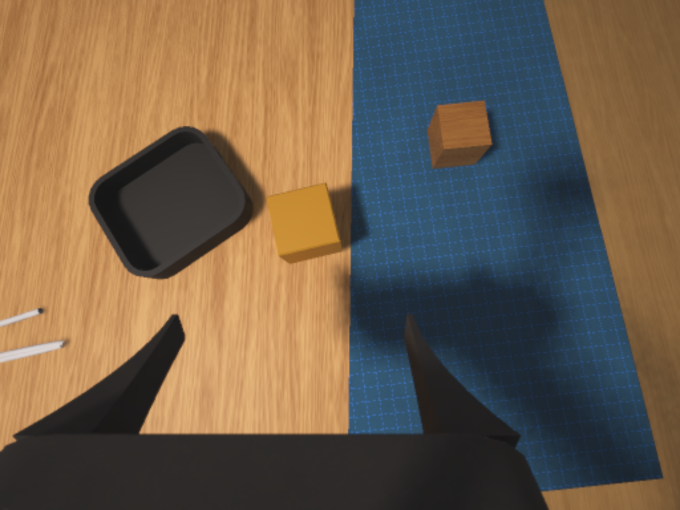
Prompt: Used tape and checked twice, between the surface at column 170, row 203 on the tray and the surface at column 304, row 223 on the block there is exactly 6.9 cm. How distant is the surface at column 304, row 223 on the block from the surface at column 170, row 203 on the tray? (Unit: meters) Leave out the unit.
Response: 0.069

